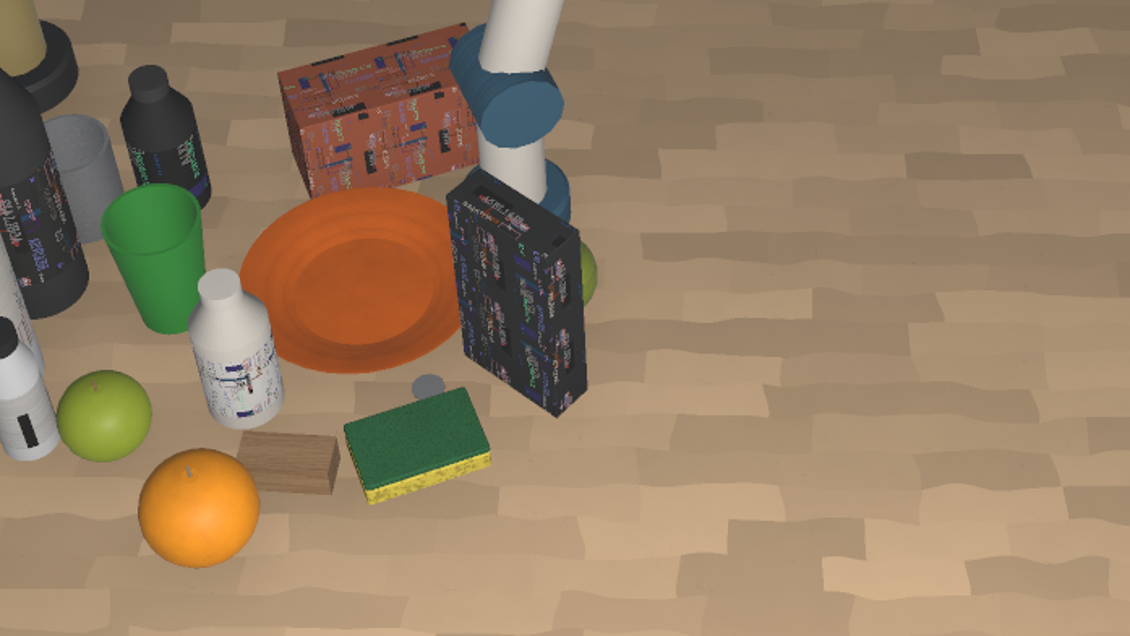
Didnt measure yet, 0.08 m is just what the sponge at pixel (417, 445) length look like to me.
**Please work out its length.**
About 0.09 m.

